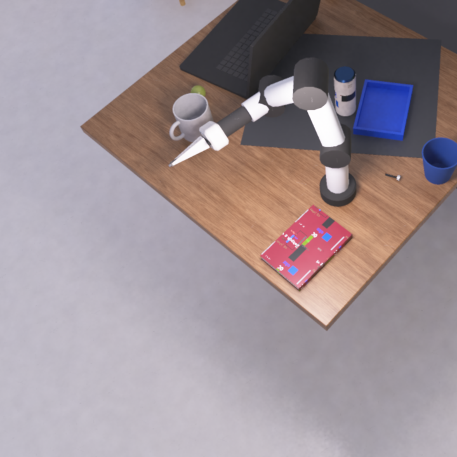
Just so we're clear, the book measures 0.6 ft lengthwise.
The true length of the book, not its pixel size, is 0.6 ft.
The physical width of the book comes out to 0.4 ft.
